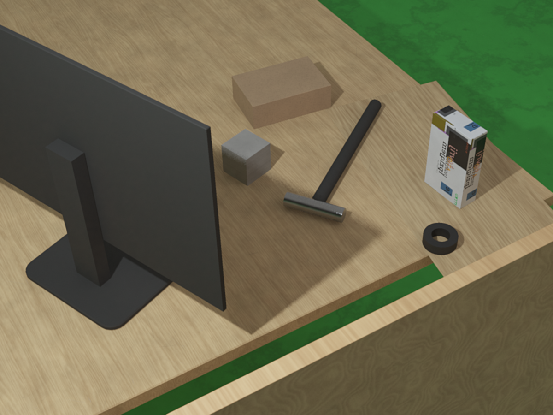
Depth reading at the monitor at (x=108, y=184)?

Approximately 1.32 m

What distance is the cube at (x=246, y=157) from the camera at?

Approximately 1.63 m

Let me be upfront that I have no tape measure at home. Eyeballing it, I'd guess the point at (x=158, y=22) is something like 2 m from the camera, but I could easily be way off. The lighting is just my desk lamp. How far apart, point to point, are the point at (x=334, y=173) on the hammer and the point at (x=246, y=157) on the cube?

Approximately 0.16 m

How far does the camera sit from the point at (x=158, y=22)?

Approximately 2.08 m

